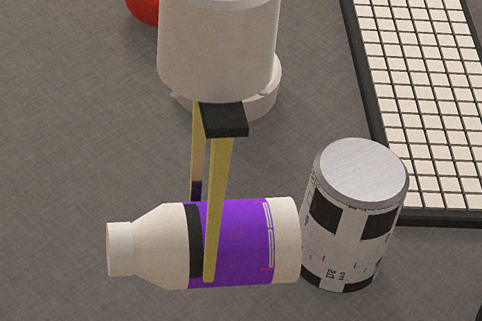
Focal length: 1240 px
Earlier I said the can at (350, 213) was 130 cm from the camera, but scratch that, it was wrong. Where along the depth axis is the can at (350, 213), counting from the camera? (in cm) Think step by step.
Real size ≈ 7.2 cm
Edges: (302, 200), (392, 230)
Size in the image = sqrt((392 - 302)^2 + (230 - 200)^2) = 95 px
Distance = focal length * real size / size in the image = 1240 * 7.2 / 95 = 94.0 cm
